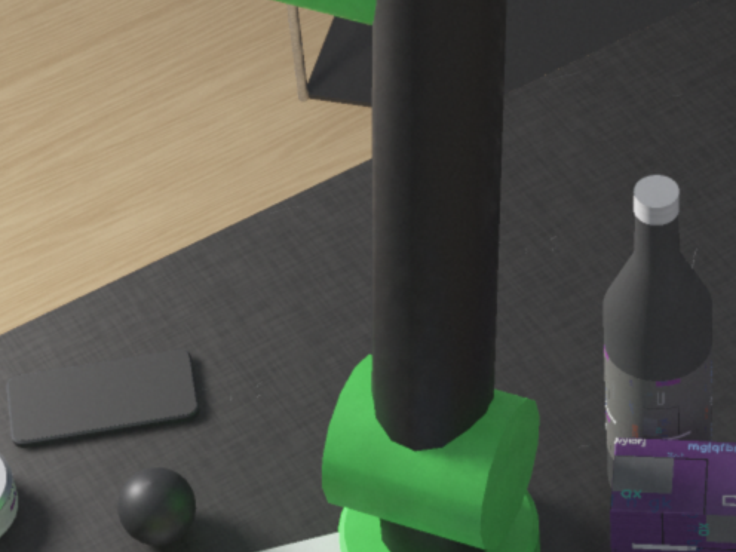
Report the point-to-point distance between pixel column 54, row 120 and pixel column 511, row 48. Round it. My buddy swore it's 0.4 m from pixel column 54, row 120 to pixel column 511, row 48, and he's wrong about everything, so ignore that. 0.5 m
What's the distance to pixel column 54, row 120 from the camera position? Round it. 3.6 m
